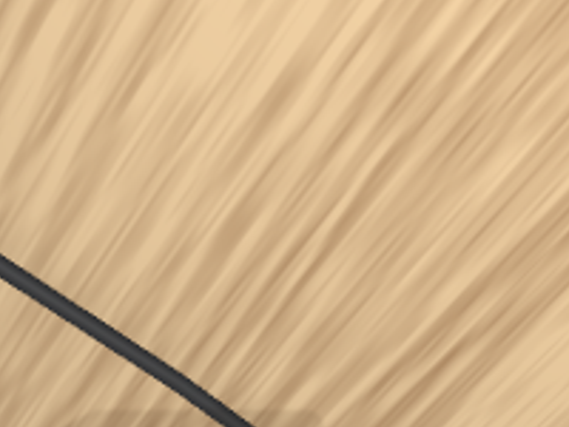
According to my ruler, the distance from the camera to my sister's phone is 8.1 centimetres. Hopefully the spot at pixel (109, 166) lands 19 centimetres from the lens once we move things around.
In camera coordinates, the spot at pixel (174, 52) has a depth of 22.4 centimetres.
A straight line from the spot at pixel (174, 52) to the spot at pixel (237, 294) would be 6.1 centimetres long.
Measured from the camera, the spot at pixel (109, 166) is 24 centimetres away.
